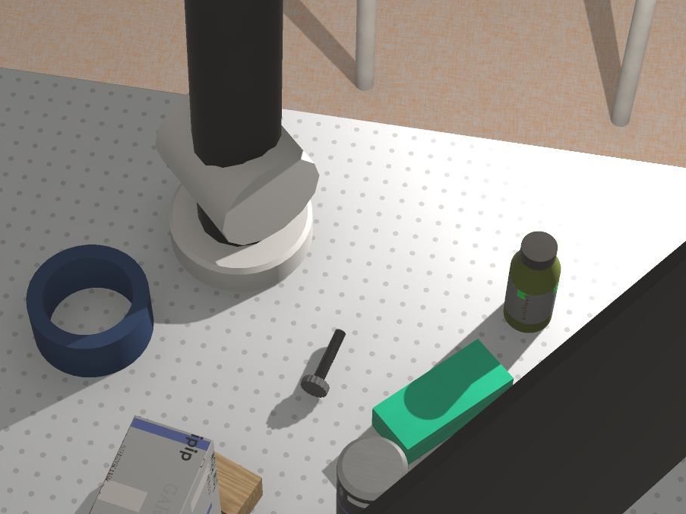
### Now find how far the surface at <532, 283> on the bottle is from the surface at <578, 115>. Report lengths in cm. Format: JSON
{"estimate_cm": 122.4}

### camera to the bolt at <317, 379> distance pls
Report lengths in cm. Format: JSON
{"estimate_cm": 152.5}

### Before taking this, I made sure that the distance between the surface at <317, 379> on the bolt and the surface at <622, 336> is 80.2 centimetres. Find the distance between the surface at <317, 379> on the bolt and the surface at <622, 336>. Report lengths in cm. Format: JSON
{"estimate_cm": 80.2}

